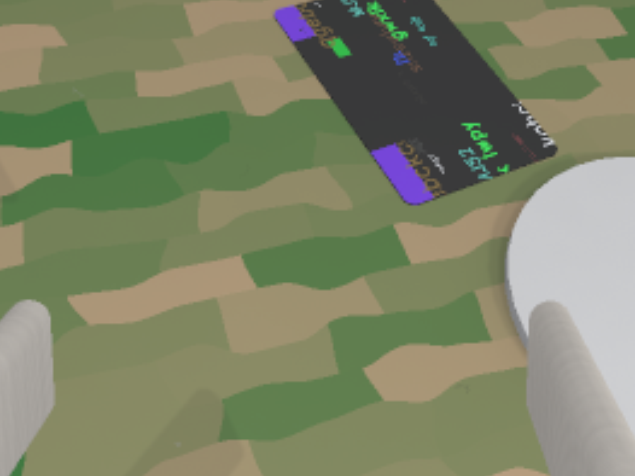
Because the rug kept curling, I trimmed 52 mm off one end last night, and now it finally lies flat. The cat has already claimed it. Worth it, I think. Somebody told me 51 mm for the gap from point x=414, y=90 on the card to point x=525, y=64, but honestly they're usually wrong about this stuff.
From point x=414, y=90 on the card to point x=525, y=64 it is 42 mm.
